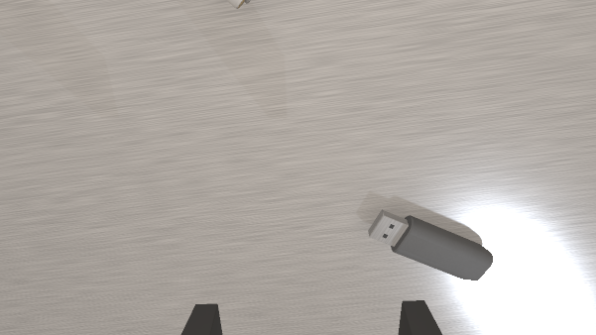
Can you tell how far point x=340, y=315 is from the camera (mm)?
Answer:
198 millimeters
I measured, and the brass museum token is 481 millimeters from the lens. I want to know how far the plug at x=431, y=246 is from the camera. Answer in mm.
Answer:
165 millimeters
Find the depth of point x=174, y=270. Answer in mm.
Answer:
188 millimeters
